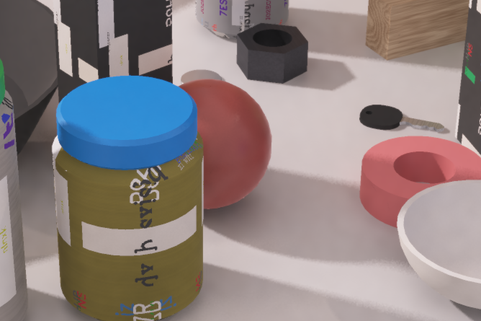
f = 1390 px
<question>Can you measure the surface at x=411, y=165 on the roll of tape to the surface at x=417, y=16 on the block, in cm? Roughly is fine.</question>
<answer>about 15 centimetres</answer>
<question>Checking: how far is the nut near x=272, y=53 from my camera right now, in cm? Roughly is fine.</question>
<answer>about 83 centimetres</answer>
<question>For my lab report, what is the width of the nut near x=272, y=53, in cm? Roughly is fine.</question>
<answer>about 4 centimetres</answer>
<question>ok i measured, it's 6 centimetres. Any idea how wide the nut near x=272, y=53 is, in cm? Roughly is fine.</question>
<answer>6 centimetres</answer>
